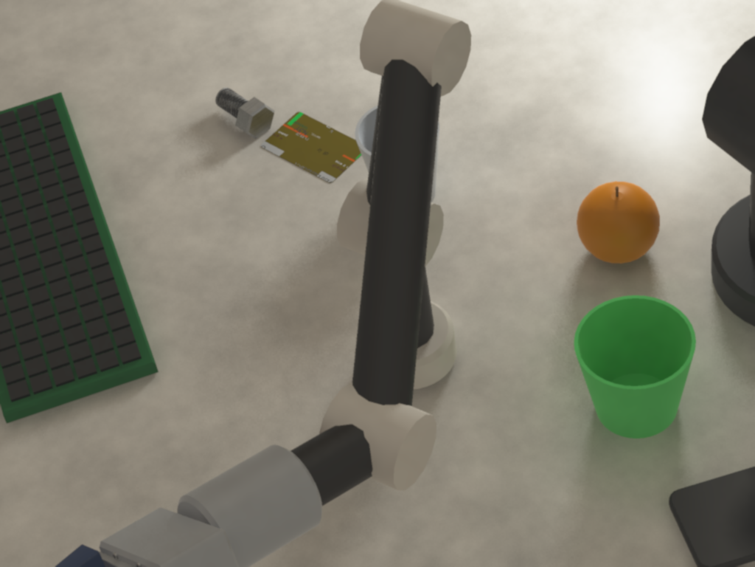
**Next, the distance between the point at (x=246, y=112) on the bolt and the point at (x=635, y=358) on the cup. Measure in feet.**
1.5 ft

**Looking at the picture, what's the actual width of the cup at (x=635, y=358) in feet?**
0.3 ft

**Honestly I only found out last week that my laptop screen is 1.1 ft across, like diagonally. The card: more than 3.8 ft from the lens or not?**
yes

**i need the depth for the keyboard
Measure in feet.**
5.6 ft

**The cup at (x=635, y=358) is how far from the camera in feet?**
5.1 ft

